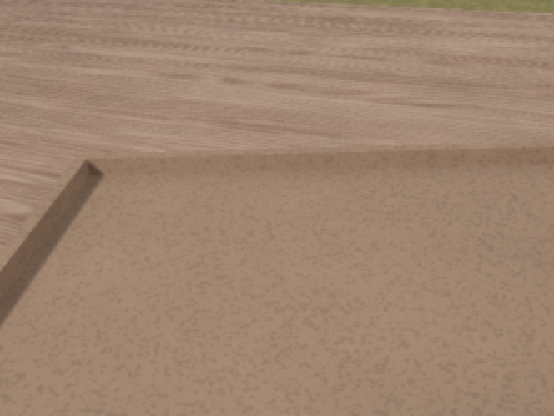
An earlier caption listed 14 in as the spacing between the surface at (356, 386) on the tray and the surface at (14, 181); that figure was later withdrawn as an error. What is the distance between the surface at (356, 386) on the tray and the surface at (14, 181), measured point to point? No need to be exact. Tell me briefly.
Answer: About 10 in, straight-line.
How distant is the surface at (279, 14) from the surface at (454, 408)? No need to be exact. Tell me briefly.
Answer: Around 21 in, point to point.
